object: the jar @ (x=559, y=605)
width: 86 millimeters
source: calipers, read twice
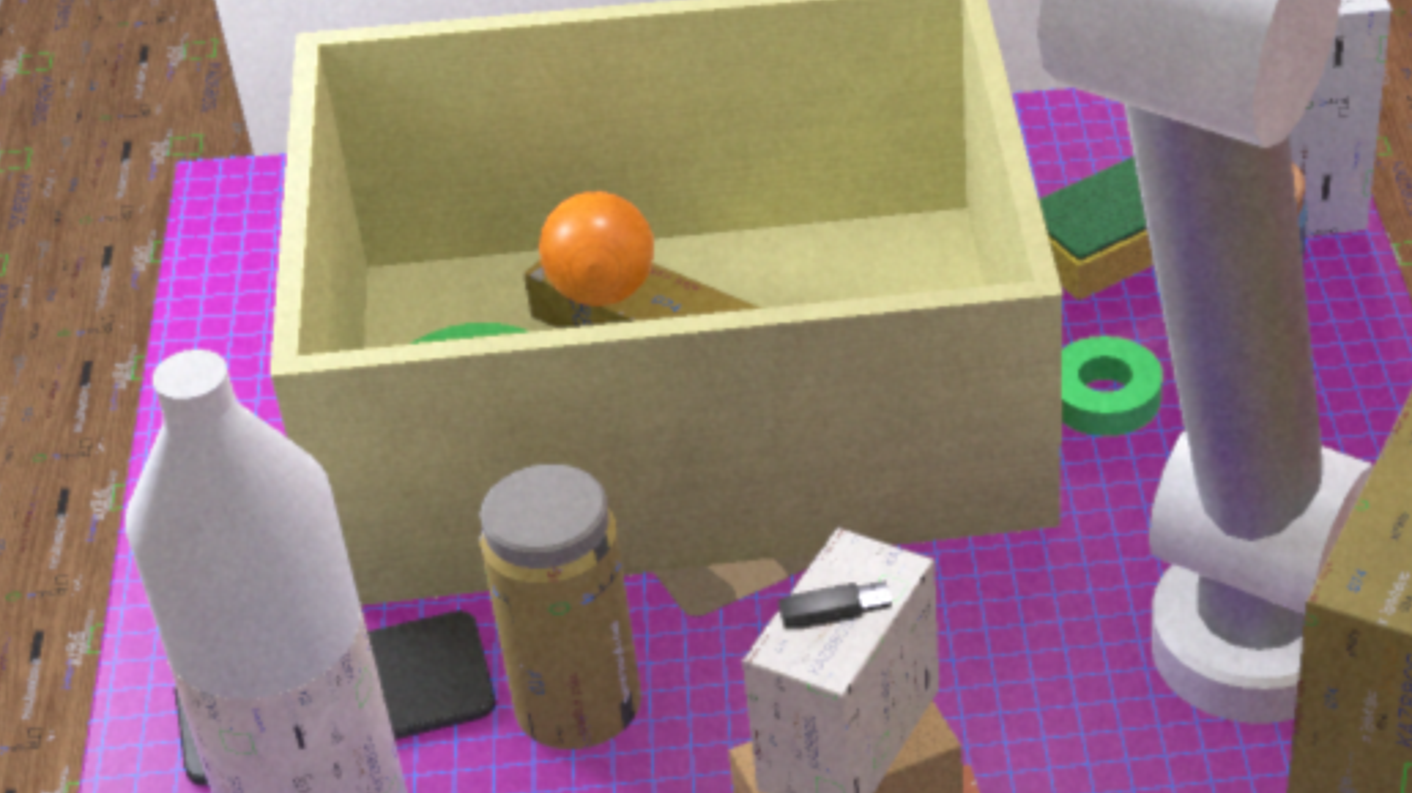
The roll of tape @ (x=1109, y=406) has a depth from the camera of 2066 millimeters.
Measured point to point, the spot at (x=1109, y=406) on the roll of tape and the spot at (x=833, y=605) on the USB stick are 670 millimeters apart.
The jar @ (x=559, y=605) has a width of 86 millimeters.
